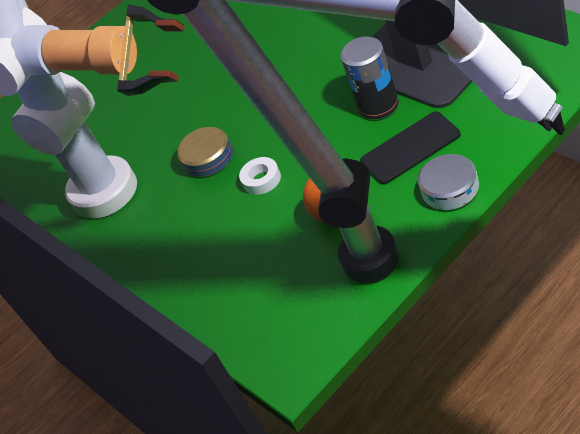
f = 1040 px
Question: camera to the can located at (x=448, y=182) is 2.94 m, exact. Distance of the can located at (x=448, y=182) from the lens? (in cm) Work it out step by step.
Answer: Distance from the camera = 294.0 cm (as stated)
No estimate is needed, so the answer is 294.0 cm.
